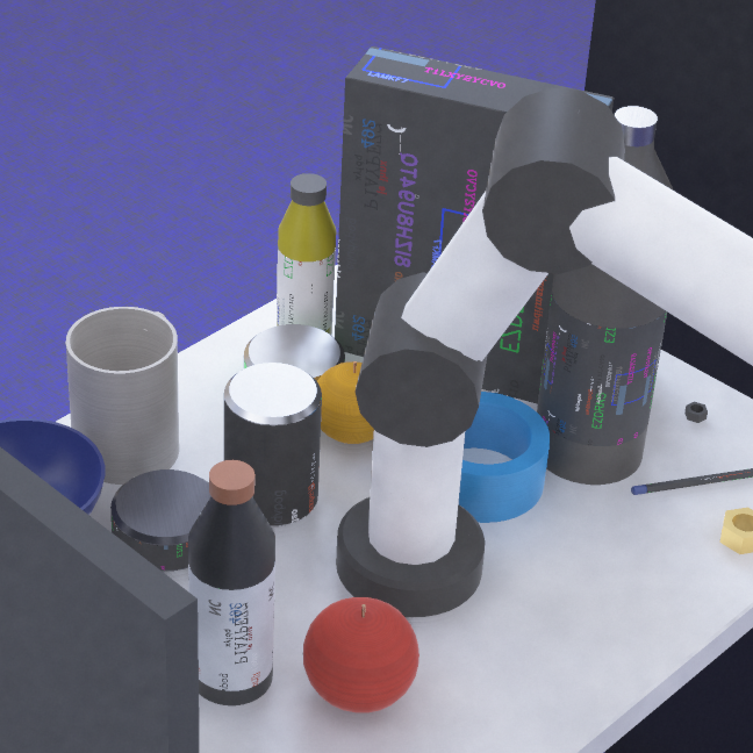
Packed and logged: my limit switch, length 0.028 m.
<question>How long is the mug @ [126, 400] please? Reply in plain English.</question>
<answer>Along its longest axis, the mug @ [126, 400] measures 0.14 m.</answer>
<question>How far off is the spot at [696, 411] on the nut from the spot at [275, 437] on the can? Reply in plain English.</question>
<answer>A straight line from the spot at [275, 437] on the can to the spot at [696, 411] on the nut would be 0.39 m long.</answer>
